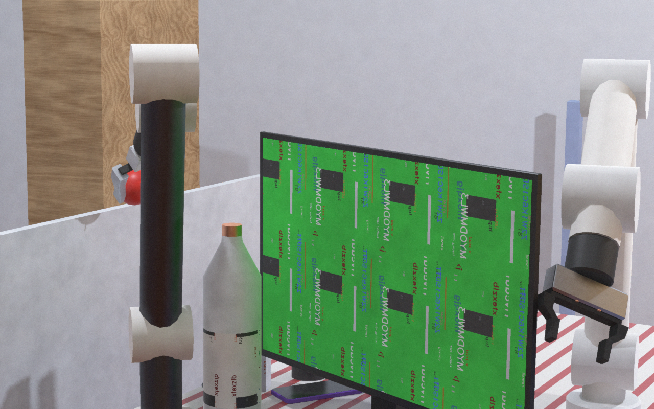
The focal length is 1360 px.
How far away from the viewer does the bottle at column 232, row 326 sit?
Around 2.01 meters
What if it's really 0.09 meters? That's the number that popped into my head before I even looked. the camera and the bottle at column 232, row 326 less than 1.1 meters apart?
No
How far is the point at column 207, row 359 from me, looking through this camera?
Around 2.03 meters
